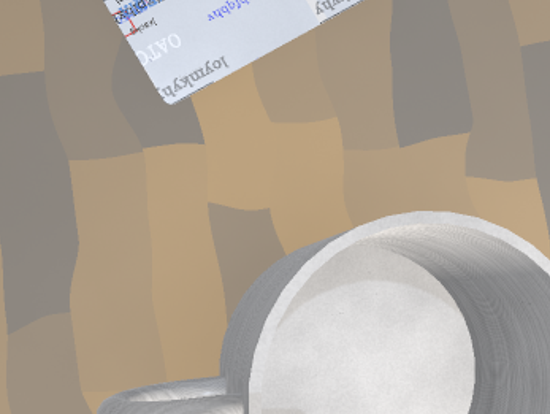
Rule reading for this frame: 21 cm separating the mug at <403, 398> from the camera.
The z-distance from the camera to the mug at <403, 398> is 21 cm.
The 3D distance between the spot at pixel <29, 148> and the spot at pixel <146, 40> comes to 4 cm.
